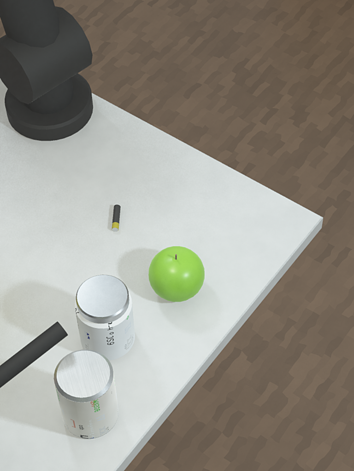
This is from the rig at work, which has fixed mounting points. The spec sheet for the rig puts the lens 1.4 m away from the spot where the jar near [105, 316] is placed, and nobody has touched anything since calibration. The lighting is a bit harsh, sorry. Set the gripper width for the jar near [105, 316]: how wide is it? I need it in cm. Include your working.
Depth = 140.0 cm (as stated)
Edge pixels: (77, 321), (132, 314)
Size in the image = sqrt((132 - 77)**2 + (321 - 314)**2) = 55 px
Focal length ~ 1040 px
Actual size = depth * size in the image / focal length = 140.0 * 55 / 1040 = 7.4 cm
